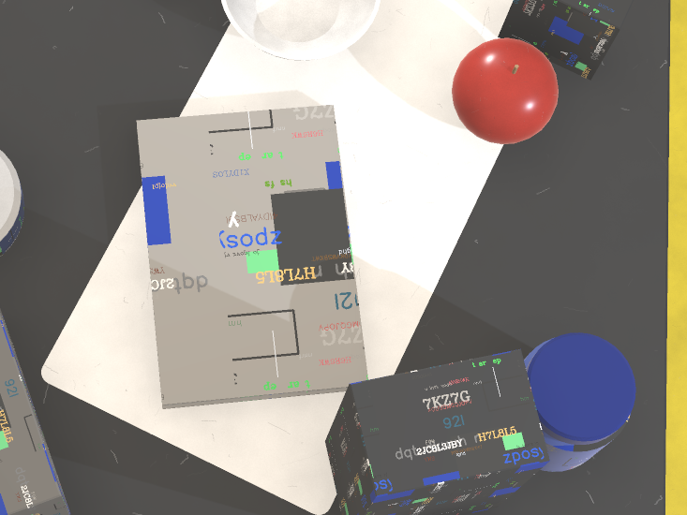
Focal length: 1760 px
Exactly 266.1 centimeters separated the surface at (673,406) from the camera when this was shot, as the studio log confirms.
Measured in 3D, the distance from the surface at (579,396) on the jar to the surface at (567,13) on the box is 33.4 centimeters.
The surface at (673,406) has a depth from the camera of 266.1 centimeters.
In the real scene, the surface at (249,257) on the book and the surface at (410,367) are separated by 16.3 centimeters, point to point.
